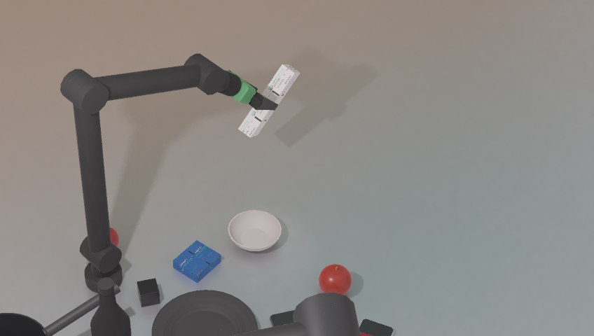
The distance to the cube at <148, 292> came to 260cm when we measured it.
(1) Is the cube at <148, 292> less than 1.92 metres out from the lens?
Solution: no
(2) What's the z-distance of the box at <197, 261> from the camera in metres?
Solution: The depth is 2.7 metres.
